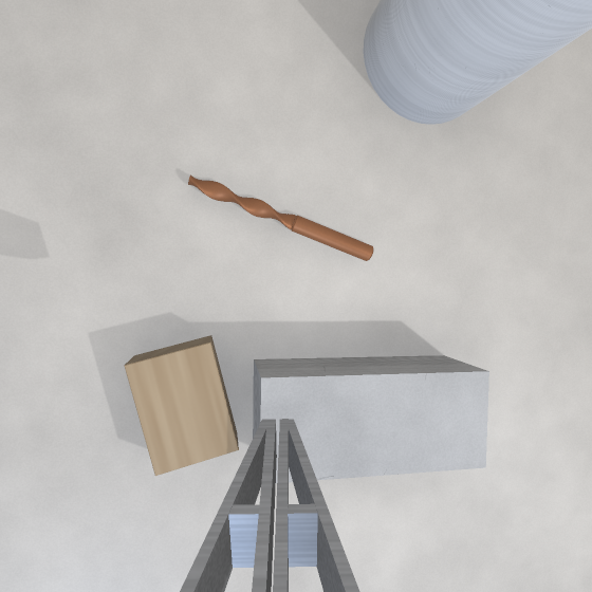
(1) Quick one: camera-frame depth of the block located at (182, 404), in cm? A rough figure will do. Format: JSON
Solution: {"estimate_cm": 18}
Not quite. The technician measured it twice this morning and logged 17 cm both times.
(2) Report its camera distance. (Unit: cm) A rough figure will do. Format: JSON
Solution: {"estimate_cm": 17}
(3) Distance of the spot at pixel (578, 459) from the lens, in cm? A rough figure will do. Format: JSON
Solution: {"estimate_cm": 23}
